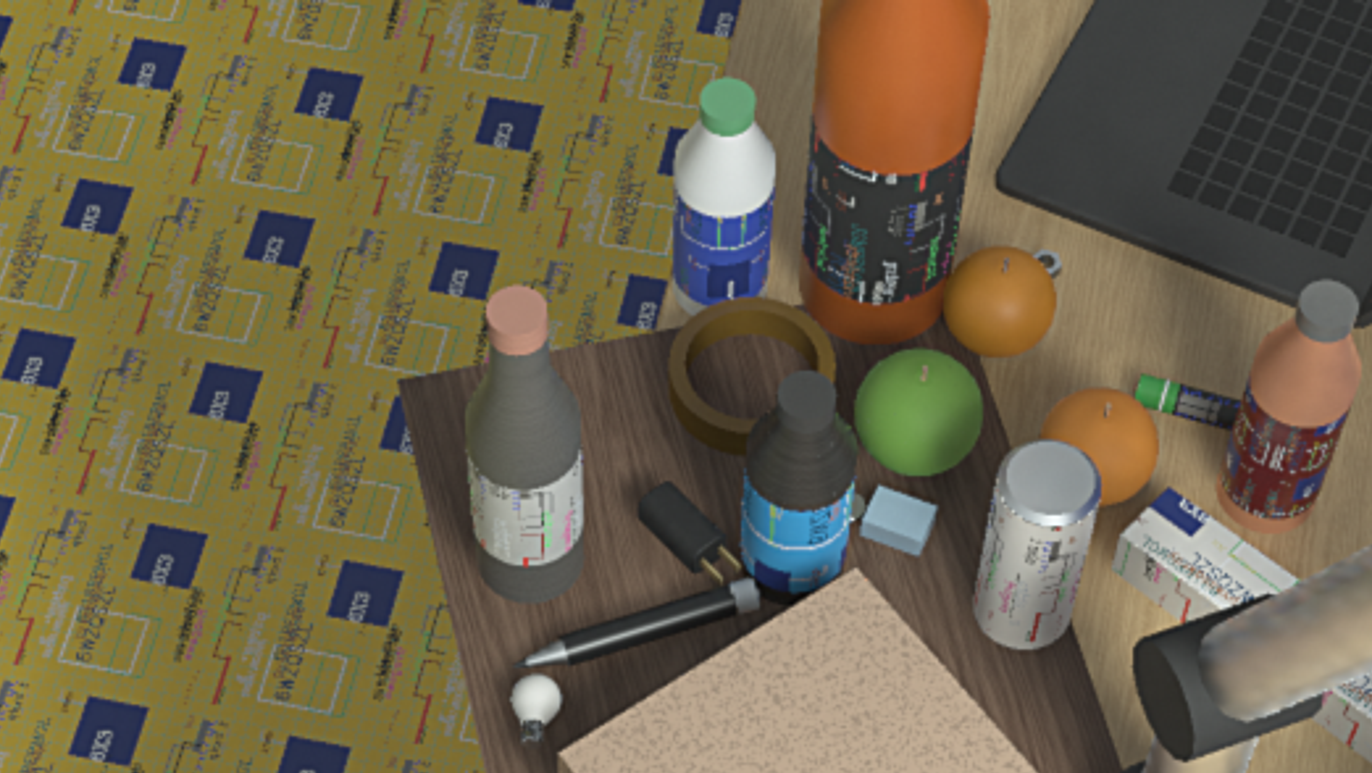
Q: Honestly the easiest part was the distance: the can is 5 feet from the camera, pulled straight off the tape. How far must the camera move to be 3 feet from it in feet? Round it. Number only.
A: 2
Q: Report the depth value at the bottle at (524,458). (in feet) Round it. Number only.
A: 5
